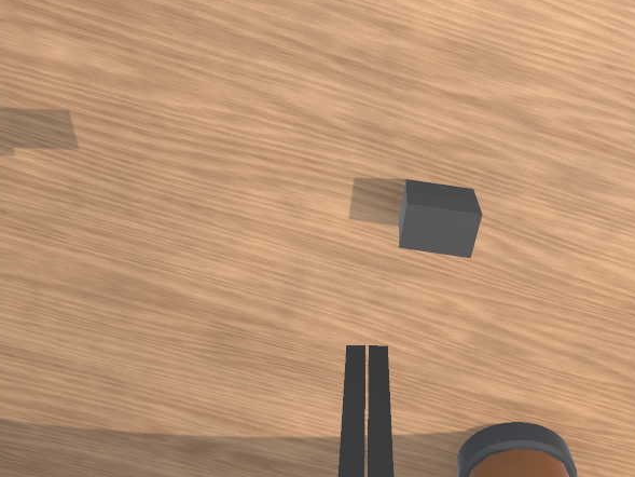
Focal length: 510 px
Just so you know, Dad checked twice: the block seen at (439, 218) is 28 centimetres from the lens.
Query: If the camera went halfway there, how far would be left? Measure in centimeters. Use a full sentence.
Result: That comes to 14 centimetres.
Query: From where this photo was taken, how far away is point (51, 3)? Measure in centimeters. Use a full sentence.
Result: The camera is separated from point (51, 3) by 29.5 centimetres.
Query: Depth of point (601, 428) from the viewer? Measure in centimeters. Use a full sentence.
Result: The range from the camera to point (601, 428) is 38.3 centimetres.
